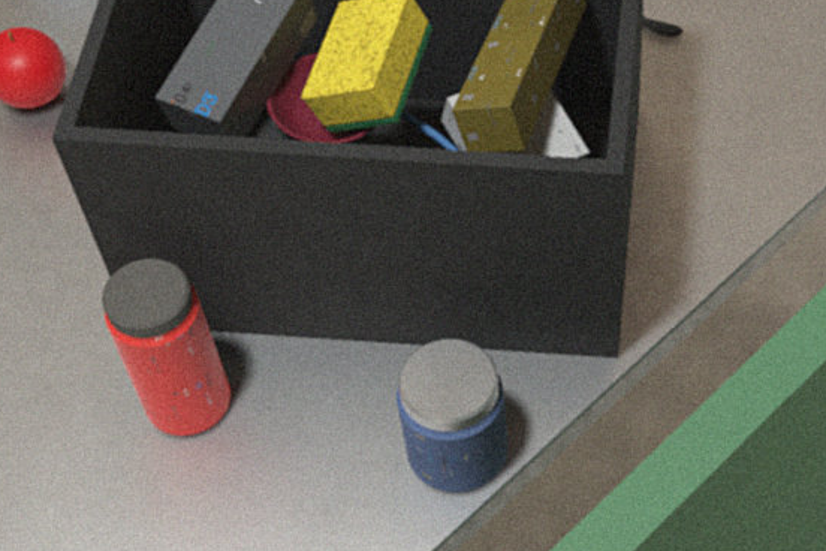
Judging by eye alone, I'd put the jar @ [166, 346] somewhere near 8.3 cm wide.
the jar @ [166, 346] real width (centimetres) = 6.2
